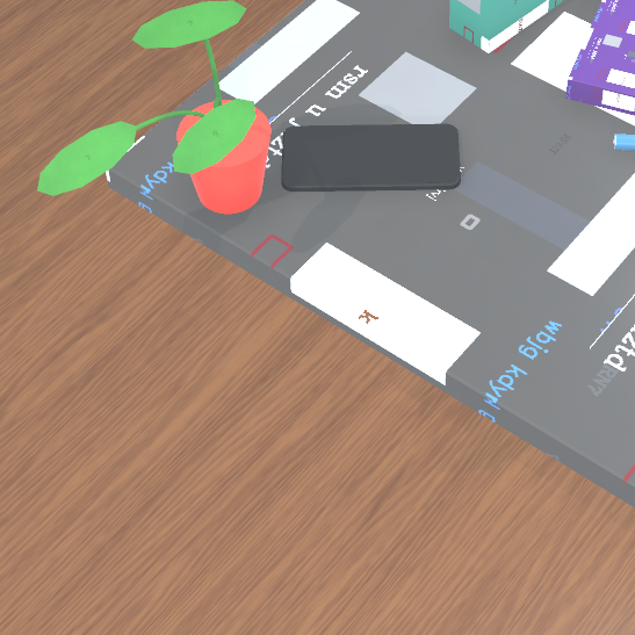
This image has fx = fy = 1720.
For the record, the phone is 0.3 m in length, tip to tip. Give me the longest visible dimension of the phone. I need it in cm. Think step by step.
Physical size ≈ 30.0 cm (your figure)
No estimate is needed, so the answer is 30.0 cm.
